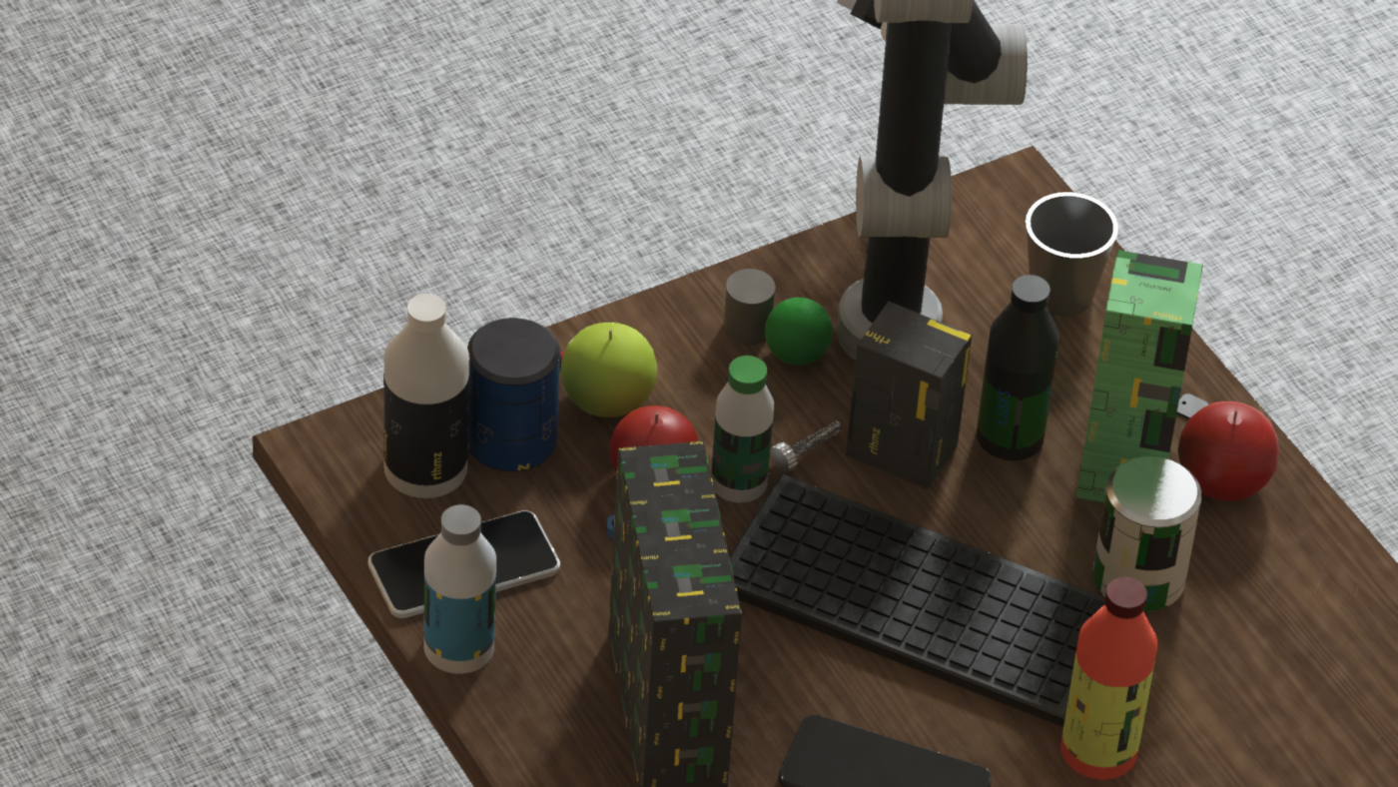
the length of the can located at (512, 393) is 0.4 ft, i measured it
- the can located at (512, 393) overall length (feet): 0.4
